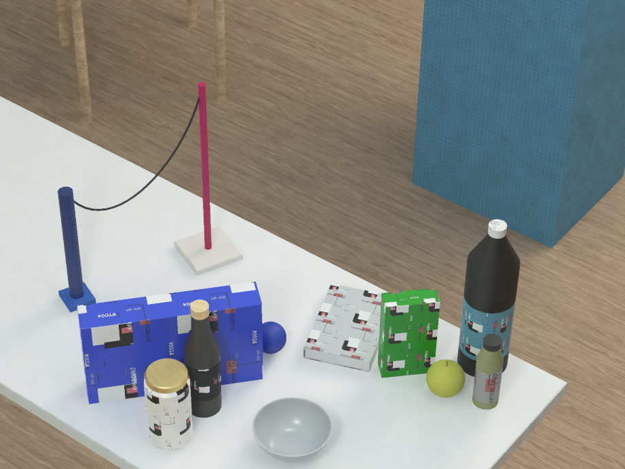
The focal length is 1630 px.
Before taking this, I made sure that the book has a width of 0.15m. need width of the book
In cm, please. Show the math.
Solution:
Physical span ≈ 15.0 cm (as stated)
No estimate is needed, so the answer is 15.0 cm.
